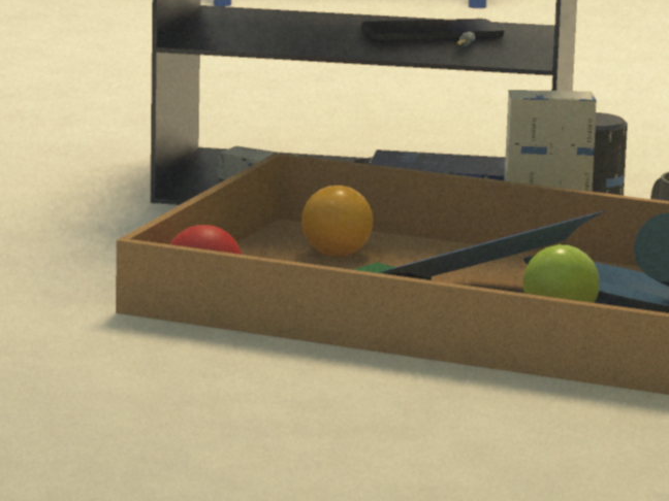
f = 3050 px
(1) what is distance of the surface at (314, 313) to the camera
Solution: 2.93 metres.
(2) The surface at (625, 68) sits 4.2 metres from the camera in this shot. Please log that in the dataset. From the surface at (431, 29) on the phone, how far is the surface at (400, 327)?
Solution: 0.66 metres.
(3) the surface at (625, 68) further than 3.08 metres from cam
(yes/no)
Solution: Yes.
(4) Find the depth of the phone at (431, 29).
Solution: 3.49 metres.
